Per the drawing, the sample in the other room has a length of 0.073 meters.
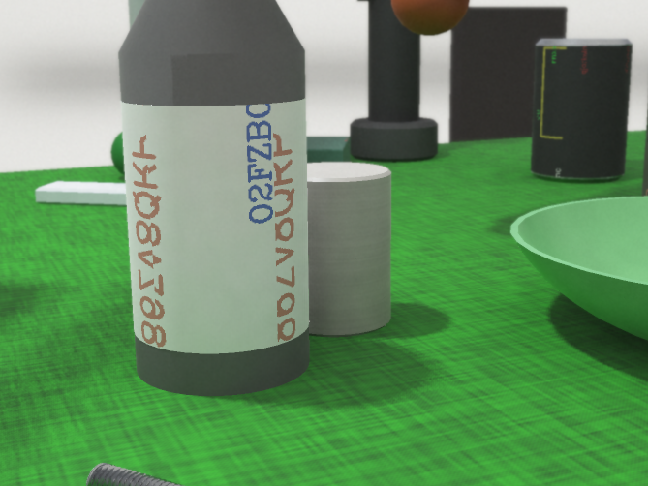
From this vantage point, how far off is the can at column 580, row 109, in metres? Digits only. 0.708
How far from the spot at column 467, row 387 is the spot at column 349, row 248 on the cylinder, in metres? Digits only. 0.076
